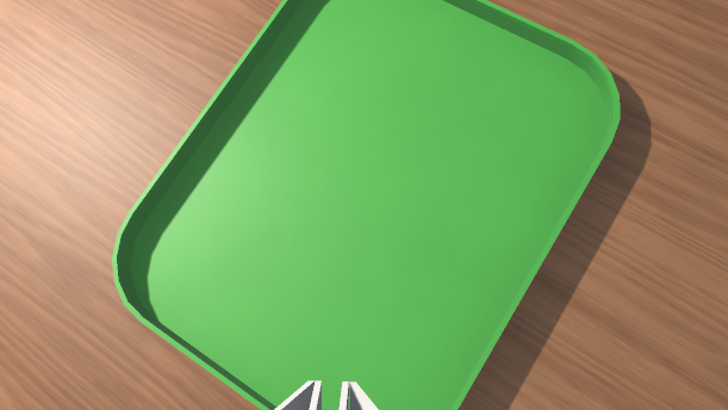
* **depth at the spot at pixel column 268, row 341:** 14.2 inches
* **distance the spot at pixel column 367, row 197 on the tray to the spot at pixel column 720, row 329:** 8.5 inches
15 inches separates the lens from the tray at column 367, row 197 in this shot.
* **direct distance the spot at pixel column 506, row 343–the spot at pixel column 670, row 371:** 3.6 inches
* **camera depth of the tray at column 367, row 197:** 15 inches
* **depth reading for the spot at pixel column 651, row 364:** 13.3 inches
